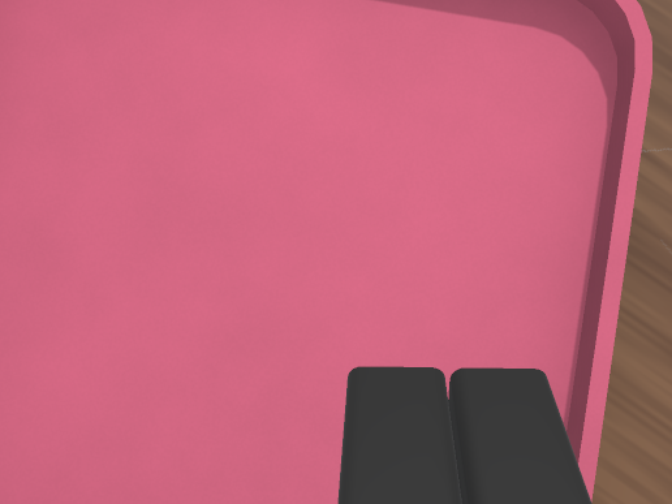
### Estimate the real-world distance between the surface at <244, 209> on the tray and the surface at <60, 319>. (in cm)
5.6

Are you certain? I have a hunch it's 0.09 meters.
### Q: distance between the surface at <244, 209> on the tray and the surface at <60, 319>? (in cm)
5.6

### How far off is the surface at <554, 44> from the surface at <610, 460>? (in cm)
11.3

